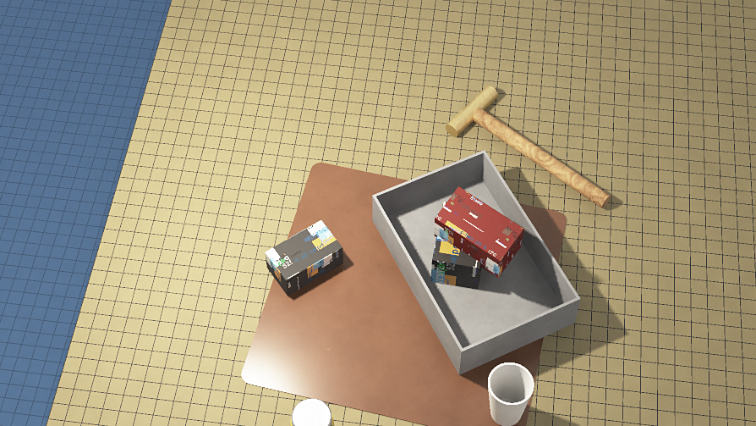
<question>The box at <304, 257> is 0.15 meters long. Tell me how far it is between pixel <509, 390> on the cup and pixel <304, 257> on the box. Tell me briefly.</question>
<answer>I get 0.5 meters.</answer>
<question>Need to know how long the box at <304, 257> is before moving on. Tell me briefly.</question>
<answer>You said it's 0.15 meters.</answer>
